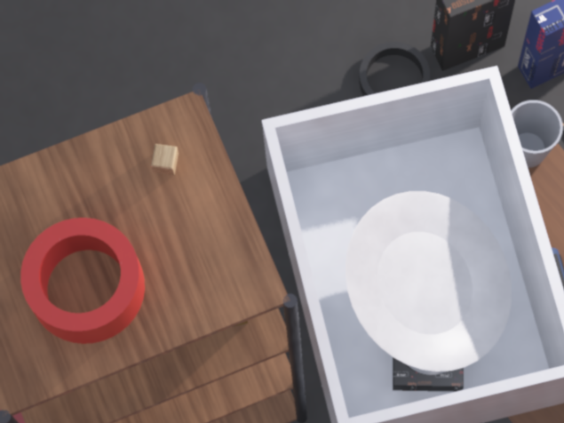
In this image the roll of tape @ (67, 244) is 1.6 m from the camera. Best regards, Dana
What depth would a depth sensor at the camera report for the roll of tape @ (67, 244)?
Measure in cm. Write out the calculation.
Depth ≈ 160.0 cm (given)
There's nothing to calculate: the depth is 160.0 cm.
